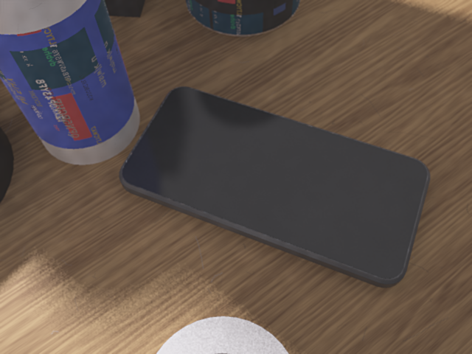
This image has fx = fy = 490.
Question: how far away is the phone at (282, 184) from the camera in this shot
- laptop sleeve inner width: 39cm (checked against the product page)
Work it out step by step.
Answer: Physical size ≈ 14.4 cm
Edge pixels: (146, 127), (417, 230)
Size in pixels = √((417 − 146)² + (230 − 127)²) = 290 px
Distance from the camera = focal length × physical size / size in pixels = 490 × 14.4 / 290 = 24.3 cm
